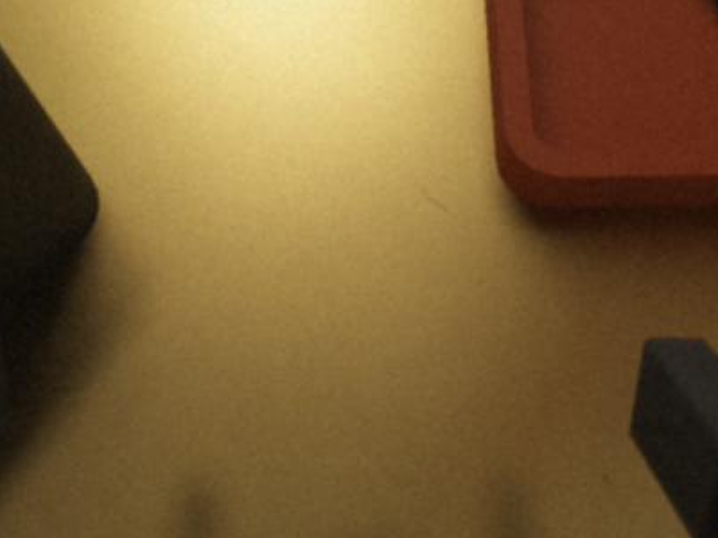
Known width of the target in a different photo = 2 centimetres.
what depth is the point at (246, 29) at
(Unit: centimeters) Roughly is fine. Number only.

25

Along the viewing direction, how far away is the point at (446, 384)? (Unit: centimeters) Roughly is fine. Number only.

21

